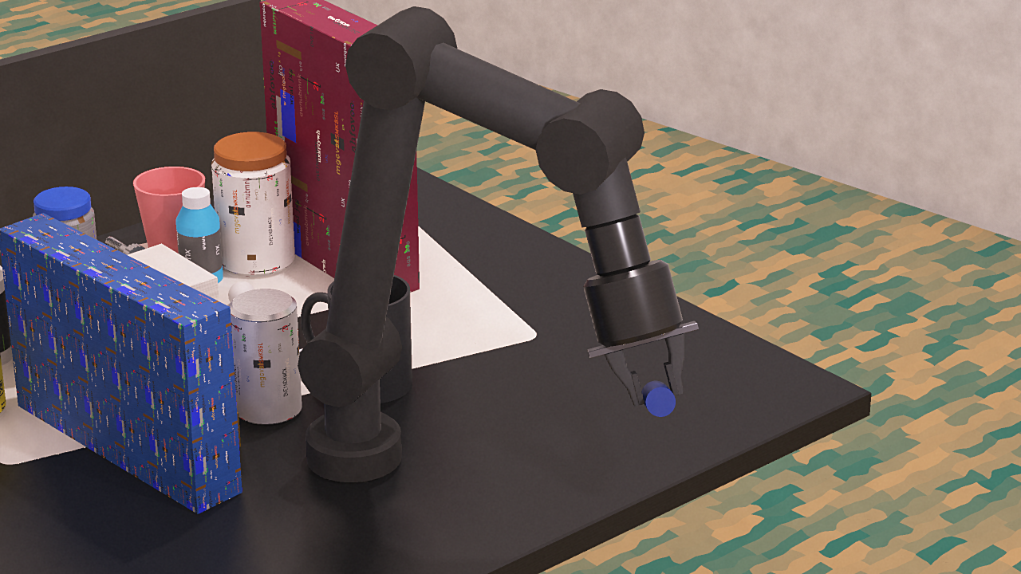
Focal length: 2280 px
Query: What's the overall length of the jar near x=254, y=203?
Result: approximately 0.16 metres
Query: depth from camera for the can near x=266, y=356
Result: approximately 2.19 metres
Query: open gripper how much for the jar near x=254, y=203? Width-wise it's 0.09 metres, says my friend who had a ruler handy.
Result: 0.09 metres
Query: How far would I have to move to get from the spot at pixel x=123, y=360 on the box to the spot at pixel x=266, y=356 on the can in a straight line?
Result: approximately 0.17 metres
